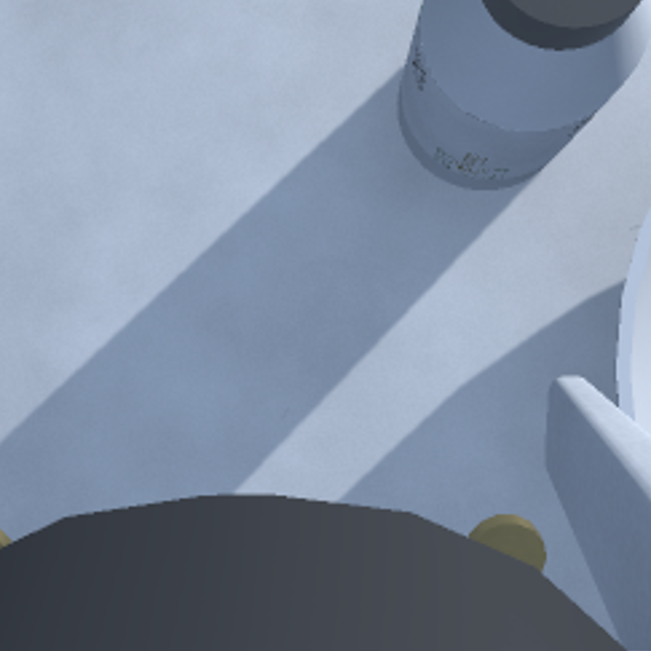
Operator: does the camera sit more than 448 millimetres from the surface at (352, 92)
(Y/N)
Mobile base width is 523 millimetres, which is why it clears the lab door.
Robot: N.
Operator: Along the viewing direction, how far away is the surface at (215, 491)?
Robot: 314 millimetres.
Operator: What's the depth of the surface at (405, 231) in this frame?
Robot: 320 millimetres.
